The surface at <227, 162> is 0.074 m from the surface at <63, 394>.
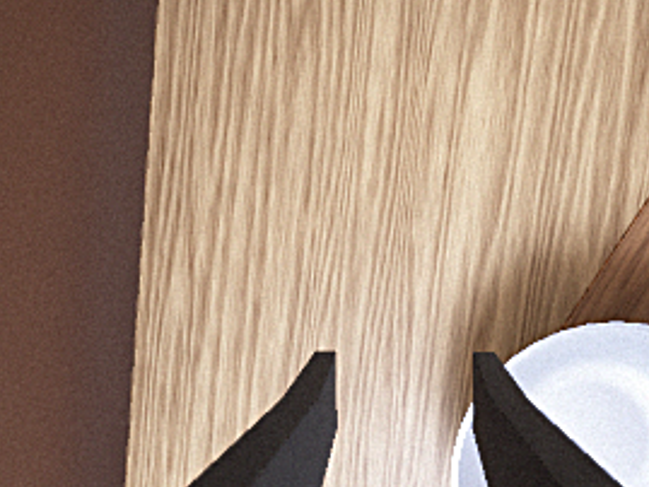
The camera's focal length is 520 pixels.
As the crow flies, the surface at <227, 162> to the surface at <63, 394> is 0.074 m.
